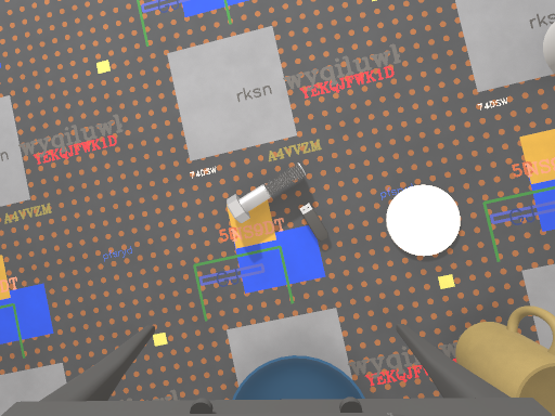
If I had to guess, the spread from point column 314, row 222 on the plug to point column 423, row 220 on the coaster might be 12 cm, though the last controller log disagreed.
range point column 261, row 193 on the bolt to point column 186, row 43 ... 23.1 cm.
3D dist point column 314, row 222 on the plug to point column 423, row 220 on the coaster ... 13.5 cm.
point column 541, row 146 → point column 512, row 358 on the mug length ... 25.3 cm.
